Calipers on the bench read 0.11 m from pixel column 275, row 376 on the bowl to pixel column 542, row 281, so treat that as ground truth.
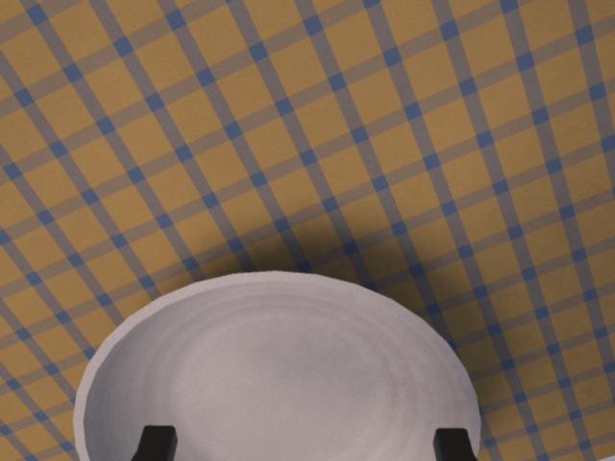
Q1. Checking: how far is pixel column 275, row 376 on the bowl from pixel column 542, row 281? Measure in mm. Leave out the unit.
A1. 110

